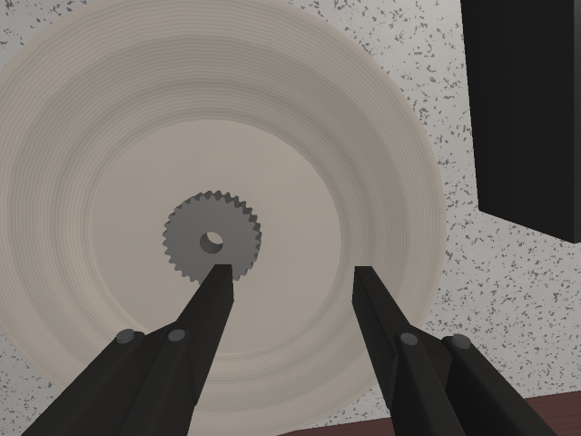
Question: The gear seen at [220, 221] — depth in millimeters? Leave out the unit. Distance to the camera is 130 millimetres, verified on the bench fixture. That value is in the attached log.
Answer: 130

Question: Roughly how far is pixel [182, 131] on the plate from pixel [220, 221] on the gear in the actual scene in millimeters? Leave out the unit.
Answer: 45

